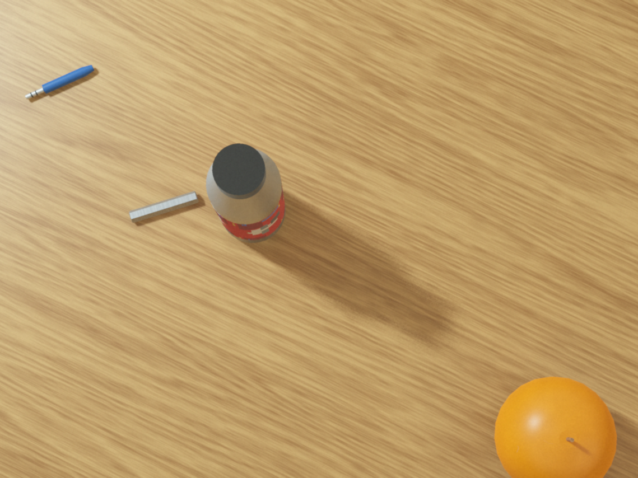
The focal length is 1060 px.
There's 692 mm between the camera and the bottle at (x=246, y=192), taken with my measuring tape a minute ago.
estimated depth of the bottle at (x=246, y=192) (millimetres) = 692
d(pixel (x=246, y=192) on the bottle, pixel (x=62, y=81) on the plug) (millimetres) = 253
